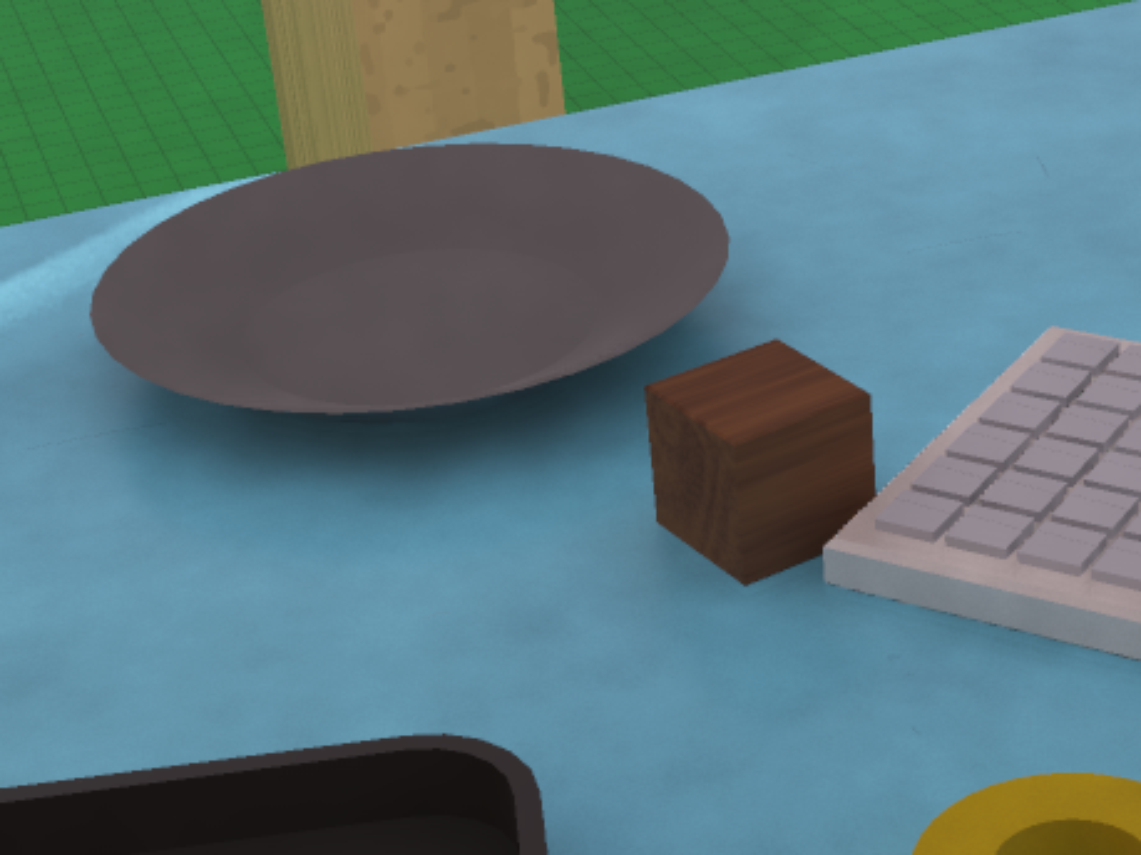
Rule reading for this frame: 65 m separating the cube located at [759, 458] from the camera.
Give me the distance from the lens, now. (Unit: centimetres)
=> That 65 m doesn't fit this picture. I'd estimate 64.6 cm.
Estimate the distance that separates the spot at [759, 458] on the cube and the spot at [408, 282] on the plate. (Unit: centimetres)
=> approximately 21.2 cm
